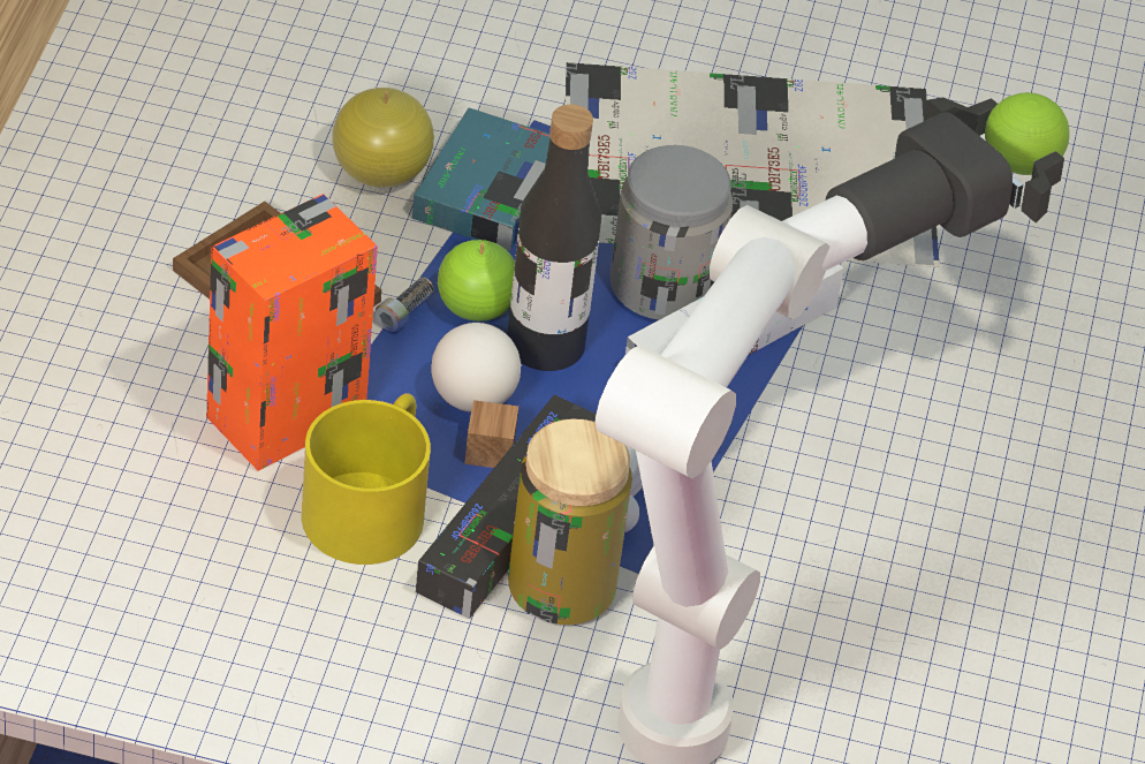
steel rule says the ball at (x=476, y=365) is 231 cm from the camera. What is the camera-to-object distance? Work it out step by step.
Depth = 231.0 cm (your figure)
There's nothing to calculate: the depth is 231.0 cm.
